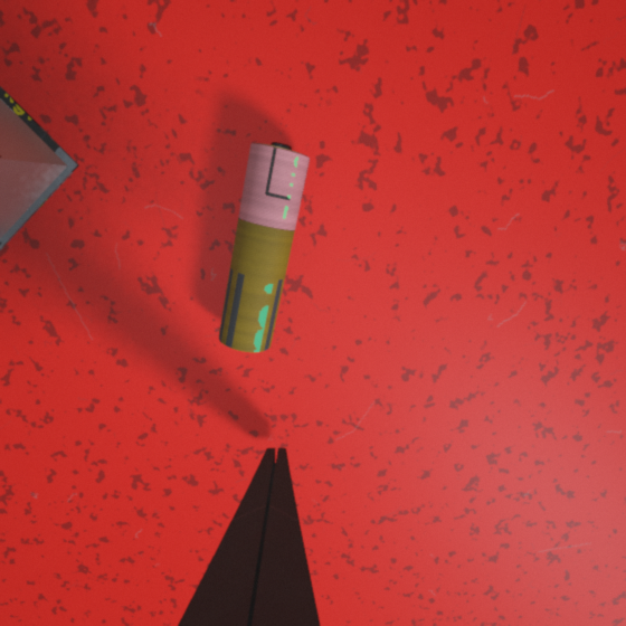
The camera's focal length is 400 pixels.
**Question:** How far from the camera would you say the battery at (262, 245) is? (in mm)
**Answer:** 96

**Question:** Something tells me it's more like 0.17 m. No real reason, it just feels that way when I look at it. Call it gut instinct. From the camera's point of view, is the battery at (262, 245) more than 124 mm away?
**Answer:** No.

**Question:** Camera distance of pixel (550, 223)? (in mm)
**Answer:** 110

